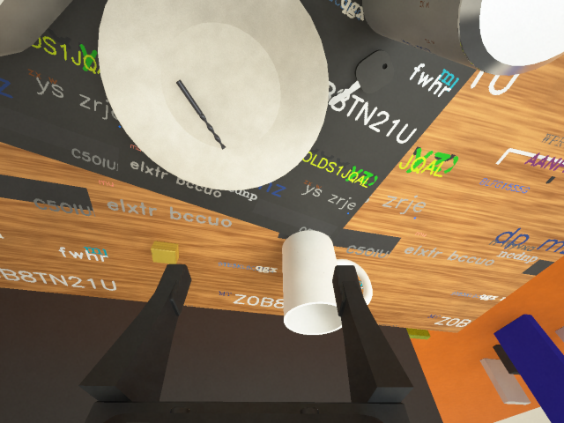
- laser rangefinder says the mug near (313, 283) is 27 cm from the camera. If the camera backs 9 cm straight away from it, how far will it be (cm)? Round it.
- 36 cm
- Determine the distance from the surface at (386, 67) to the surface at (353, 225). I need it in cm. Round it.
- approximately 18 cm
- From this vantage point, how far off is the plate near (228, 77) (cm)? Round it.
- approximately 21 cm
